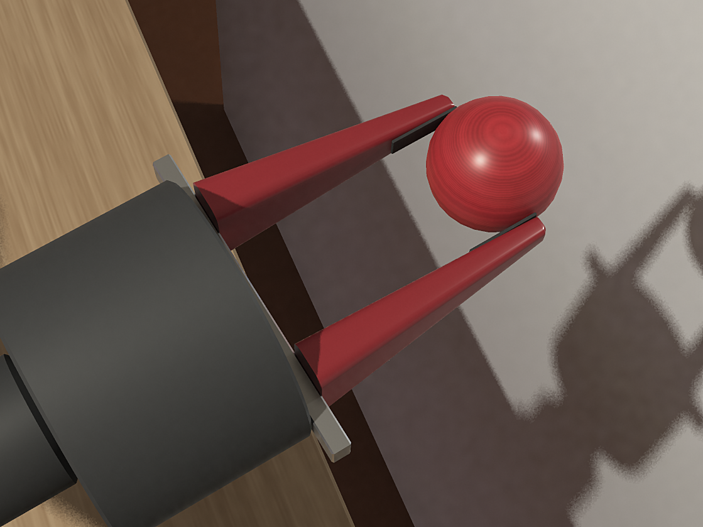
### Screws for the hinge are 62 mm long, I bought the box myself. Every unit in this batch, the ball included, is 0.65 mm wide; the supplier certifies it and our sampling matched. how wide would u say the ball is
That 0.65 mm doesn't fit this picture. I'd estimate 39 mm.

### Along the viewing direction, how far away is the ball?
338 mm from the camera.

